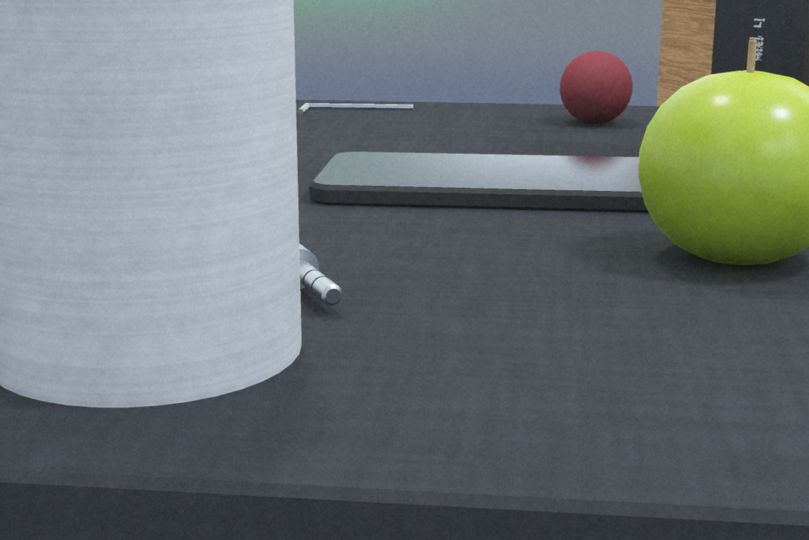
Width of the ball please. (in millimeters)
Looks like 39 mm.
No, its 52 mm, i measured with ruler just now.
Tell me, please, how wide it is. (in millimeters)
The answer is 52 mm.
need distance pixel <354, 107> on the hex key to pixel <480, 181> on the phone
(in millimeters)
I get 338 mm.
